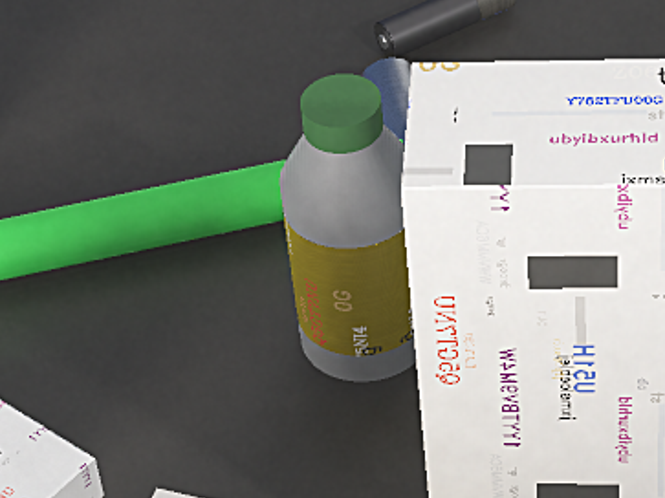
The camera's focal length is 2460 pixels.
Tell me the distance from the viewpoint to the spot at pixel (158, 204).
around 1.025 metres
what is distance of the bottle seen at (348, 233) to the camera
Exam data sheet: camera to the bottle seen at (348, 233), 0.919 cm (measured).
That 0.919 cm doesn't fit this picture. I'd estimate 0.919 metres.
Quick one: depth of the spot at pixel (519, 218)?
around 0.756 metres
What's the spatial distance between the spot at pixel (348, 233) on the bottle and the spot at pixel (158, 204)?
around 0.132 metres
